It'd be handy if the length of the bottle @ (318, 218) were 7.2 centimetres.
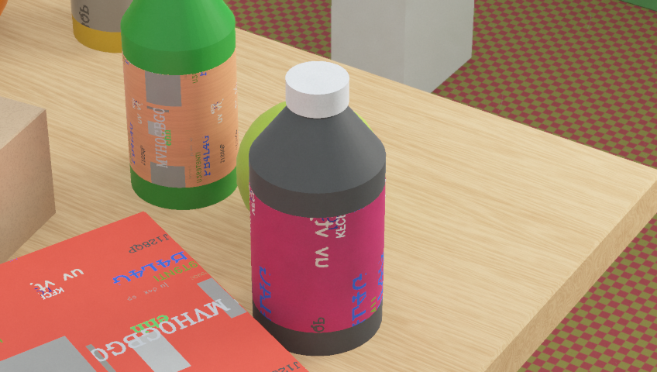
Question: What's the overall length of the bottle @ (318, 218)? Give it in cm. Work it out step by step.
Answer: Depth ~ 93.6 cm
Edge pixels: (317, 61), (317, 356)
Size in pixels = 356 - 61 = 295 px
Focal length ~ 1930 px
Real size = depth * size in pixels / focal length = 93.6 * 295 / 1930 = 14.3 cm
